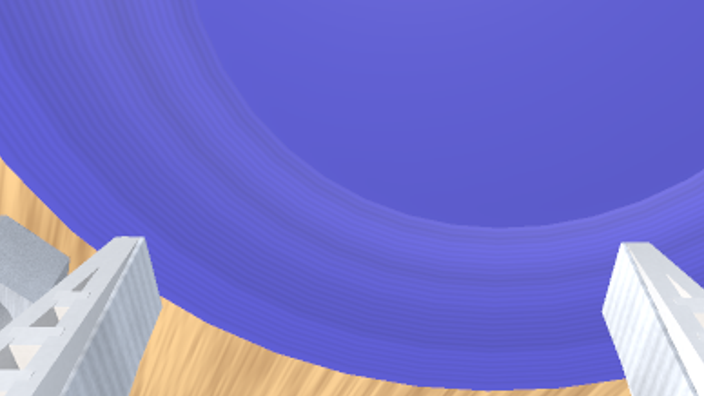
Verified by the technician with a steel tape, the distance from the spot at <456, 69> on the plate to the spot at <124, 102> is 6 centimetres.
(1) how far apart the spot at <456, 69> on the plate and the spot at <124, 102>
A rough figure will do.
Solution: 6 centimetres
